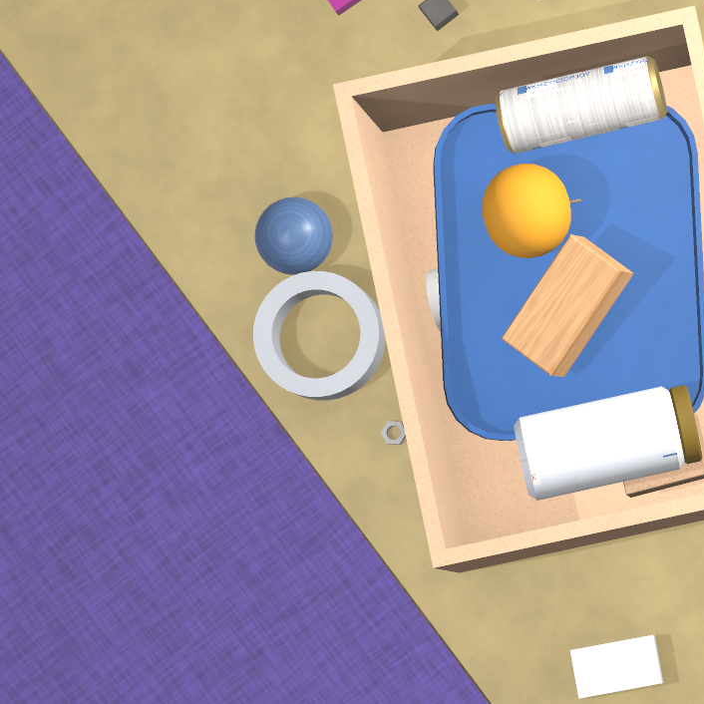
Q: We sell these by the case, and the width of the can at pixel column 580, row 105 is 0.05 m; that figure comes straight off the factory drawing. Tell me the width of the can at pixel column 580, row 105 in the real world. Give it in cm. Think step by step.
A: Physical size = 5.0 cm (as stated)
There's nothing to calculate: the width is 5.0 cm.
